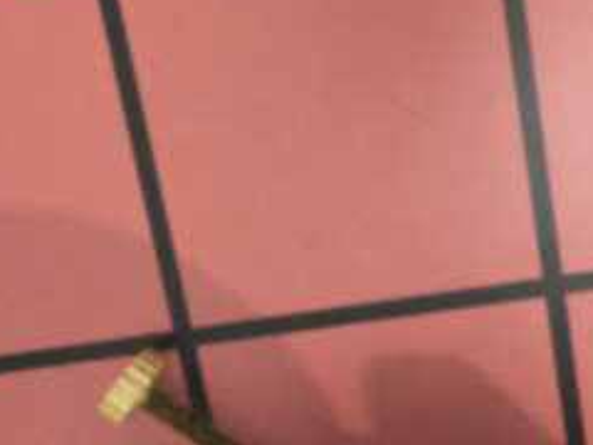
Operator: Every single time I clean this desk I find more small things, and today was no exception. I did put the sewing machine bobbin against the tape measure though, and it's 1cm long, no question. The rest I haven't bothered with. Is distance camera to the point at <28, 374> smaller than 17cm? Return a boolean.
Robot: true
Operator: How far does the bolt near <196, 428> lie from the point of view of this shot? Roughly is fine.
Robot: 13cm
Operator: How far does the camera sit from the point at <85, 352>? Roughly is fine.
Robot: 14cm
